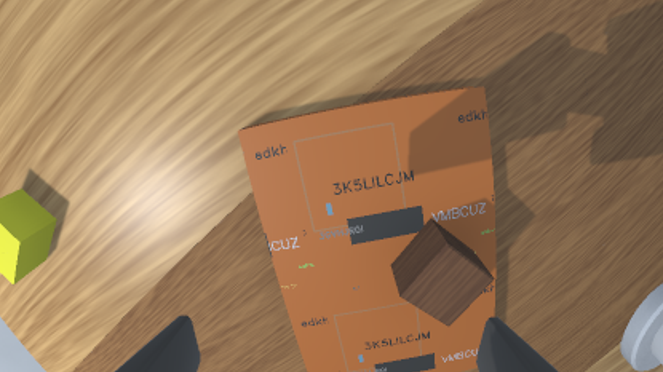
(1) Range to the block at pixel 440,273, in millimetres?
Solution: 155
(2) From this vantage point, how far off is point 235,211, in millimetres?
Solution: 199
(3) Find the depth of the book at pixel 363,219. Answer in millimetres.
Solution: 183
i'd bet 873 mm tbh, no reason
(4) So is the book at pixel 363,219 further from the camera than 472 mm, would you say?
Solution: No.
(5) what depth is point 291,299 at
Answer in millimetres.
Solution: 196
